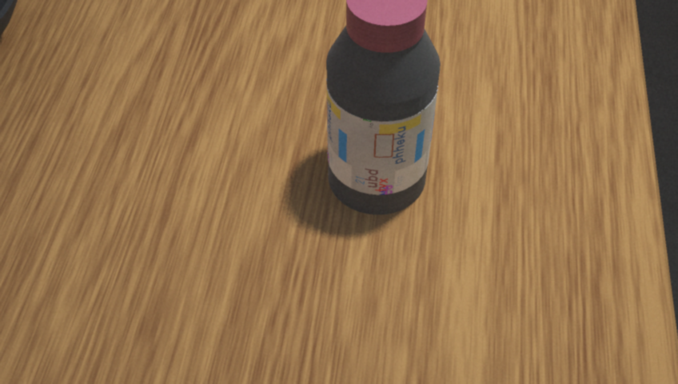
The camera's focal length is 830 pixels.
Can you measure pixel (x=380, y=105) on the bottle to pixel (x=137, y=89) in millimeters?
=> 160 millimeters
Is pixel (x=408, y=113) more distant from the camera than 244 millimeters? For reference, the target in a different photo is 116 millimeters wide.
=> Yes
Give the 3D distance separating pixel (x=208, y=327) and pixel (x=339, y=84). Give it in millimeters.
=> 112 millimeters
